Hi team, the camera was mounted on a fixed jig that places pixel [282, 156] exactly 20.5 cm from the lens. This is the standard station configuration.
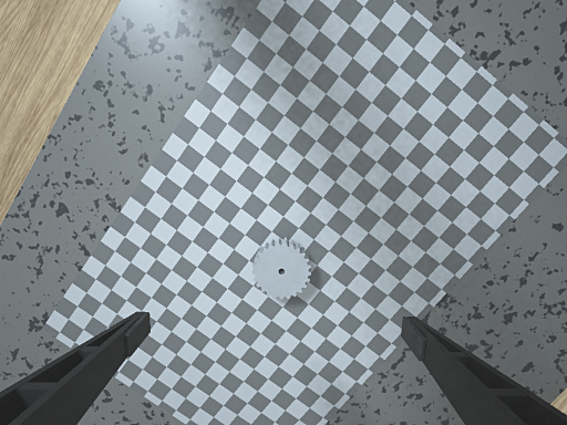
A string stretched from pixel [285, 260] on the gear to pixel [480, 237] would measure 15.2 cm.
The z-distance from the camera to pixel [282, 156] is 20.5 cm.
